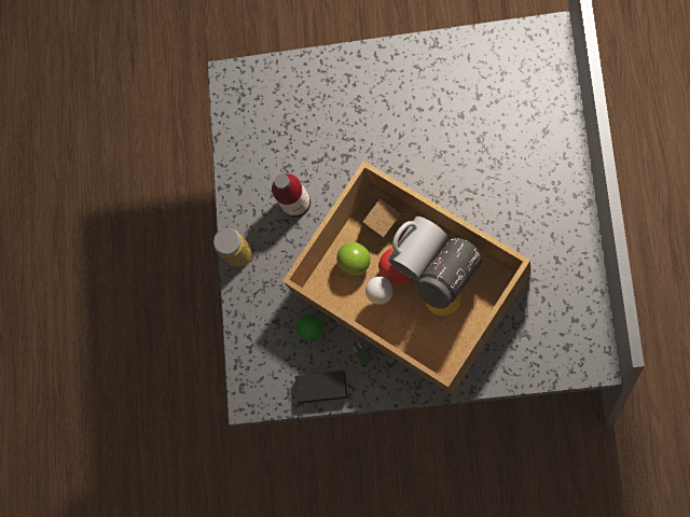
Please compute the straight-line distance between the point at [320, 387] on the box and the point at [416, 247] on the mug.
0.4 metres
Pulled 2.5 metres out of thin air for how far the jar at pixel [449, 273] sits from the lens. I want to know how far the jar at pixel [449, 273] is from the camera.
2.4 metres
